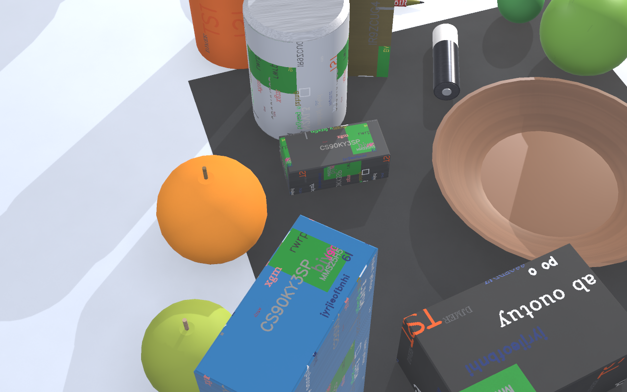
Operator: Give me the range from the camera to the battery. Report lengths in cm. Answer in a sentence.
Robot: Seen from the camera, the battery lies at a depth of 61.7 cm.
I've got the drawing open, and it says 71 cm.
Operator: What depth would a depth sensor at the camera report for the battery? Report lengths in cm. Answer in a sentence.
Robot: The camera sees the battery at a depth of 71 cm.
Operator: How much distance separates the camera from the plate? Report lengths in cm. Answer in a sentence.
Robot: Seen from the camera, the plate lies at a depth of 65.8 cm.
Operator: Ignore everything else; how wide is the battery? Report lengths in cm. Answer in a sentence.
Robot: Measured across, the battery comes to 2.3 cm.
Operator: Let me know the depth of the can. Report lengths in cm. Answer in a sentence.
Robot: The can is at a depth of 60.2 cm.
